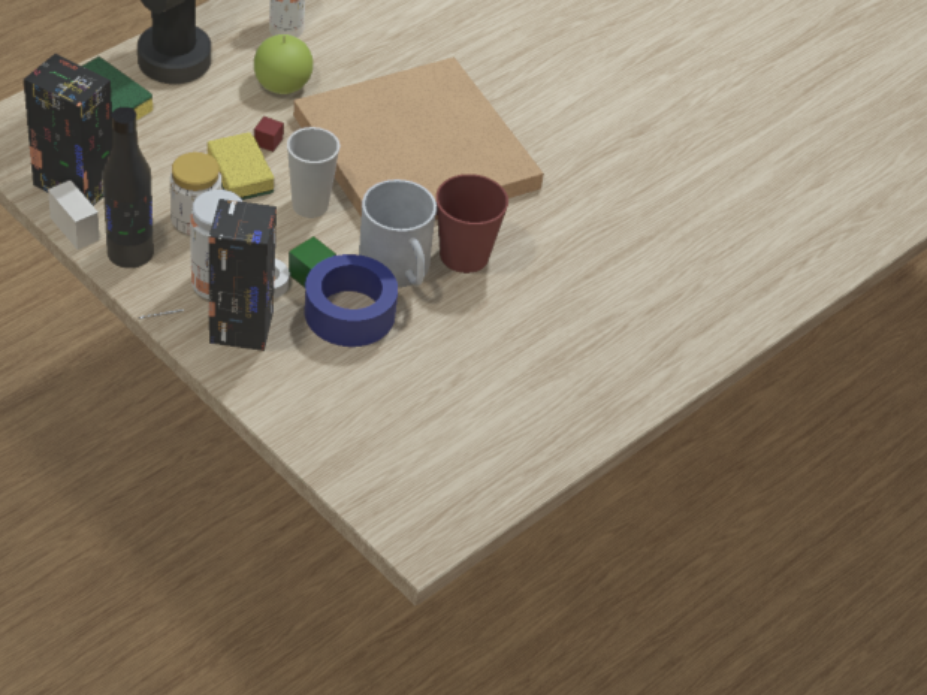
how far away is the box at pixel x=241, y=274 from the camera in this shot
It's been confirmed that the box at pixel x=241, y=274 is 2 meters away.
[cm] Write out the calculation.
Distance from the camera = 200.0 cm (given)
Answer: 200.0 cm
